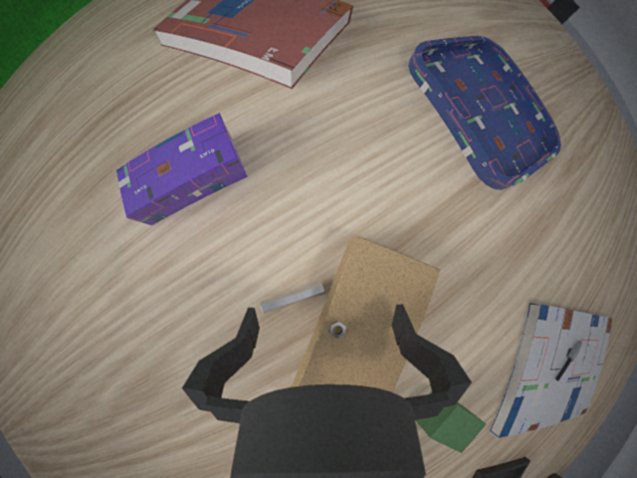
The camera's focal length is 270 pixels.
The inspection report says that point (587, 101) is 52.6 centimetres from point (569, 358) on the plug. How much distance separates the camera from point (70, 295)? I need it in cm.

approx. 20.7 cm

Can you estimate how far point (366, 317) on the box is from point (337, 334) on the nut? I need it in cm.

approx. 2.6 cm

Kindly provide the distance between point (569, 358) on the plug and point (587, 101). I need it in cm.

52.6 cm

